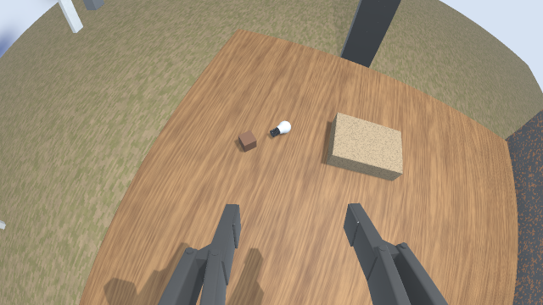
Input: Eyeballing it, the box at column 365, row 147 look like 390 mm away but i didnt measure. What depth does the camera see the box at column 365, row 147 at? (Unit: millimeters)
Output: Approximately 392 mm.
